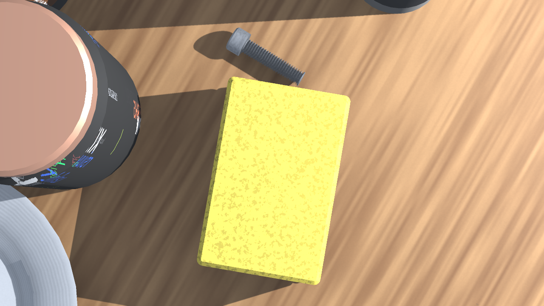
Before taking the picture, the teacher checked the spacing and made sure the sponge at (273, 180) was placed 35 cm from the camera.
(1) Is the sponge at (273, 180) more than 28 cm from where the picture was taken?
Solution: yes
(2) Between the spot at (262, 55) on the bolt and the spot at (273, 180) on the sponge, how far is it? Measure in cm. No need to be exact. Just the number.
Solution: 5
